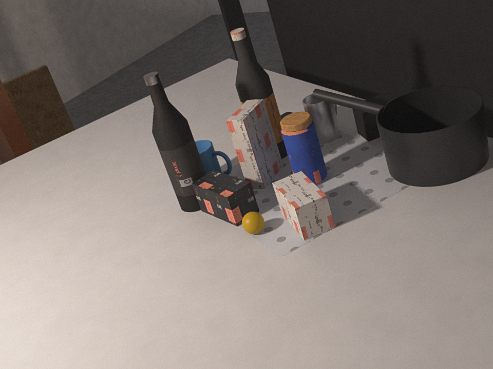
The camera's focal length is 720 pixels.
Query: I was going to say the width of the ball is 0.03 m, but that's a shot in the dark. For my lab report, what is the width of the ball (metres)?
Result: 0.04
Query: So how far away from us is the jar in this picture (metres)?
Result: 1.43
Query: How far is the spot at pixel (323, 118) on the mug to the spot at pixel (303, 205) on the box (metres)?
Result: 0.37
